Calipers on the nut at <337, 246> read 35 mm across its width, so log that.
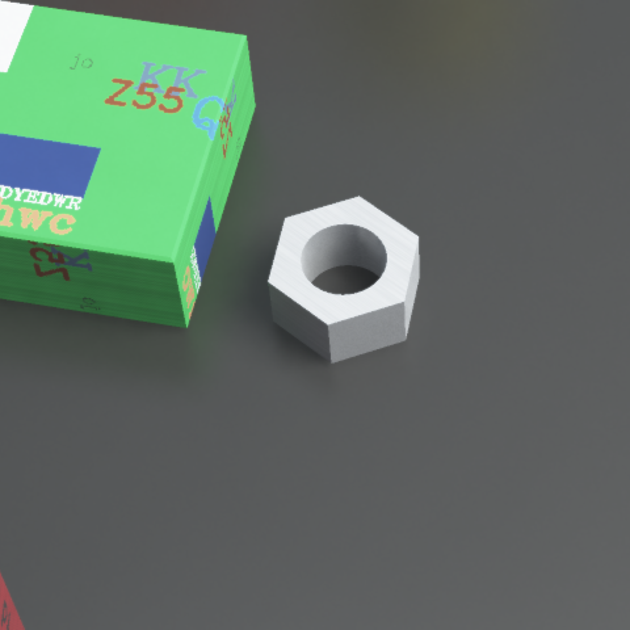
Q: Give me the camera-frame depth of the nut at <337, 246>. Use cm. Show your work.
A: Real size = 3.5 cm (your figure)
Opposite edges: (273, 264), (414, 295)
Size in the image = √((414 - 273)² + (295 - 264)²) = 144 px
Focal length ≈ 1950 px
Distance from the camera = focal length × real size / size in the image = 1950 × 3.5 / 144 = 47.4 cm
